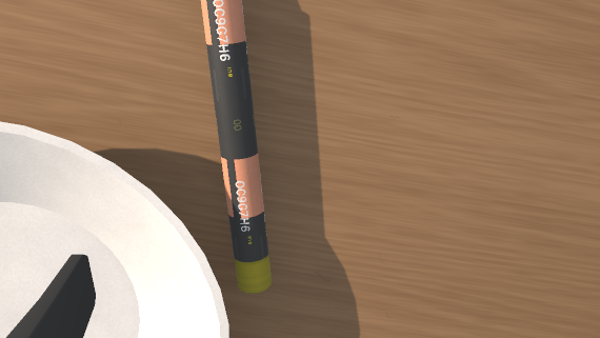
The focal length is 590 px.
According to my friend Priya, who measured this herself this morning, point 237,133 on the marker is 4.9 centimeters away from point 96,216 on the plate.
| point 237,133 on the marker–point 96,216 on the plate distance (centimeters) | 4.9 |
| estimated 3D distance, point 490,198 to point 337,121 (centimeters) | 5.4 |
